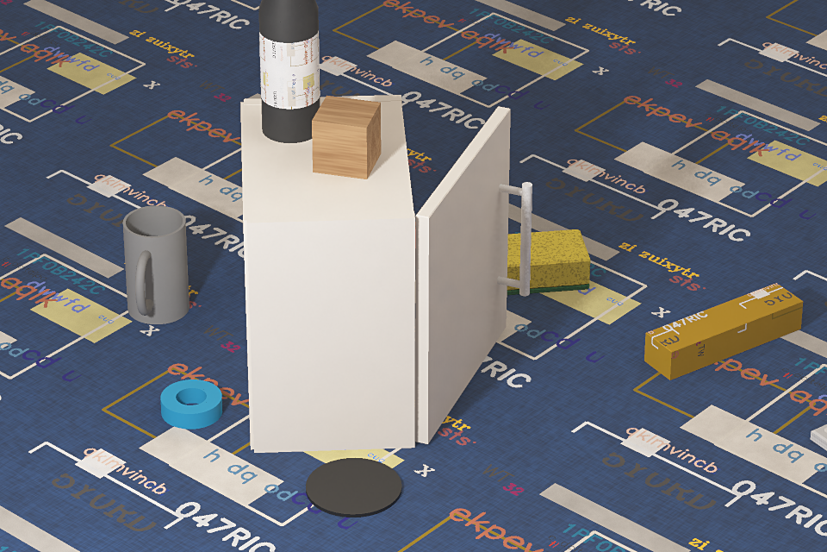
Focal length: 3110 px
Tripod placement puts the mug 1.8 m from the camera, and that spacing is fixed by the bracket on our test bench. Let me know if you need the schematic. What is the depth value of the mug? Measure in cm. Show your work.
Depth = 180.0 cm (given)
No estimate is needed, so the answer is 180.0 cm.
